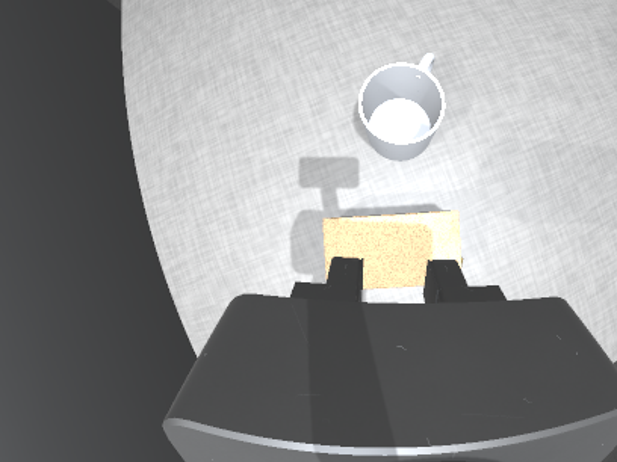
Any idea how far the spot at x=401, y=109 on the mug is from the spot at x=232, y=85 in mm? roughly 230 millimeters
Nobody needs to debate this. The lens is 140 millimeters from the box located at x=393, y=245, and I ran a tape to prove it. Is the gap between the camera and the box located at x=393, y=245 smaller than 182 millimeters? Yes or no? yes
